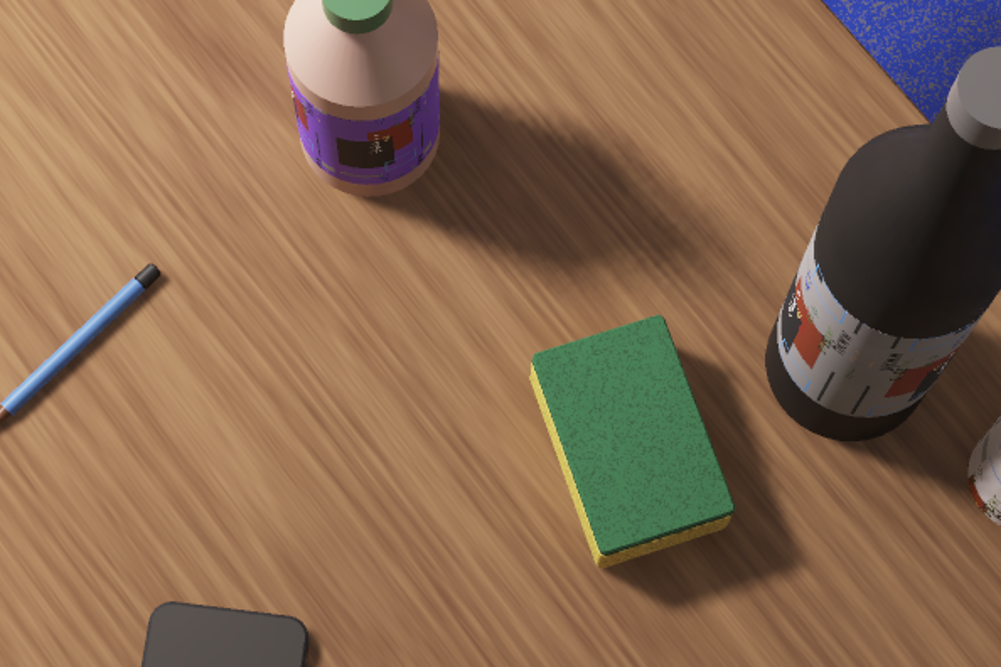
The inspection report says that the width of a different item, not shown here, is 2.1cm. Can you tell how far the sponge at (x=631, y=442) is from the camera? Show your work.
True span: about 6.6 cm
Endpoints: (562, 464), (700, 415)
Apparent span = sqrt((700 - 562)^2 + (464 - 415)^2) = 146 px
Focal length: about 2160 px
Distance from the camera = focal length * true span / apparent span = 2160 * 6.6 / 146 = 97.6 cm
